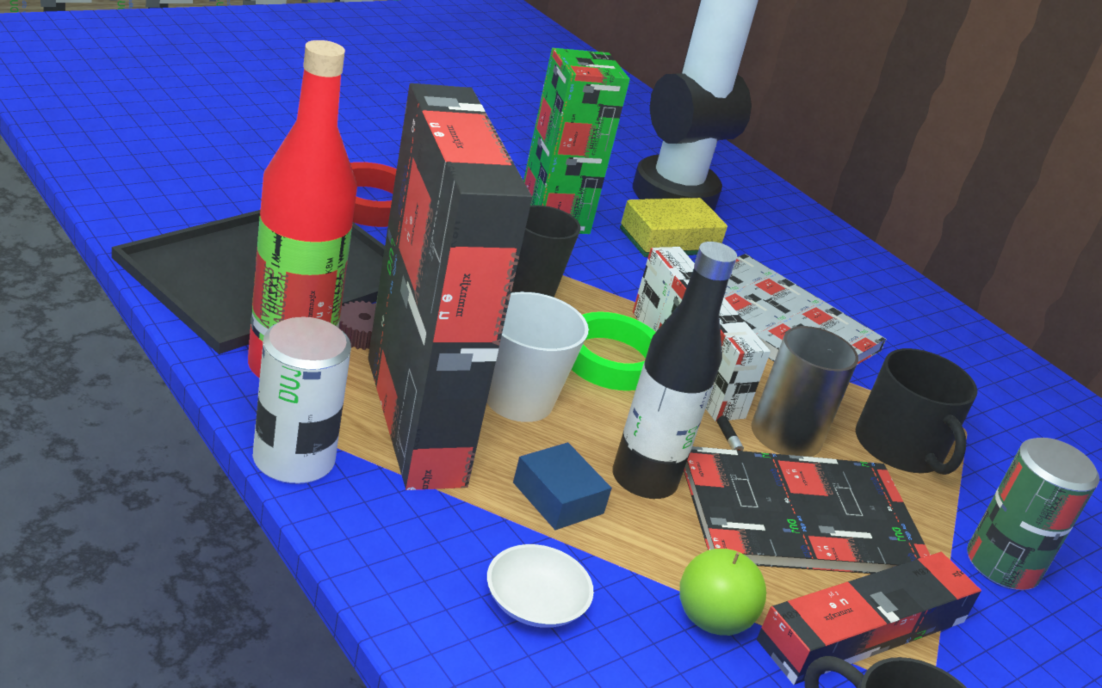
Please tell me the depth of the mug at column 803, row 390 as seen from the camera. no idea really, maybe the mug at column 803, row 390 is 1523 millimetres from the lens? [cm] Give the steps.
True span ≈ 12.2 cm
Opposite edges: (779, 452), (827, 331)
Span in the image = sqrt((827 - 779)^2 + (452 - 331)^2) = 130 px
Focal length ≈ 1240 px
Distance from the camera = focal length * true span / span in the image = 1240 * 12.2 / 130 = 116.4 cm
